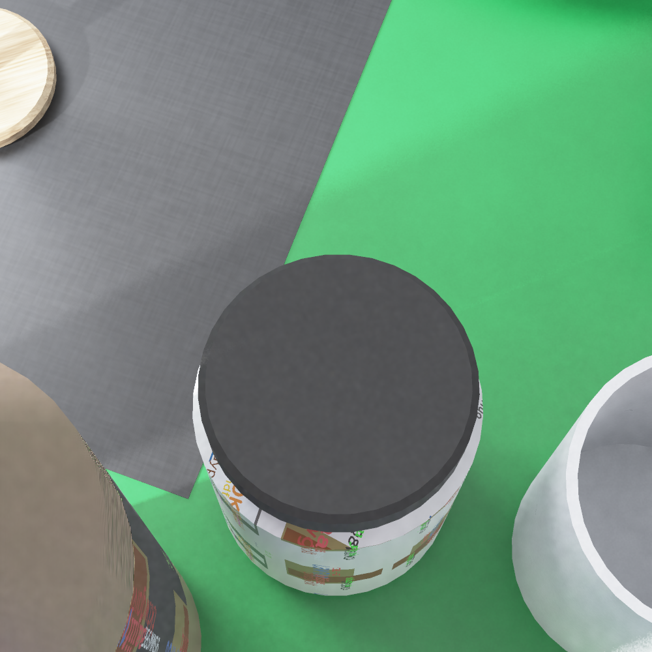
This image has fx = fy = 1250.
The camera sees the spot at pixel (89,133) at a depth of 45.7 centimetres.
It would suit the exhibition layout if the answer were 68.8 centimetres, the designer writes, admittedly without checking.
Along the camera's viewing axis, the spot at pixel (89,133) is 45.7 centimetres out.
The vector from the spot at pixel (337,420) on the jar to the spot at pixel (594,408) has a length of 6.9 centimetres.
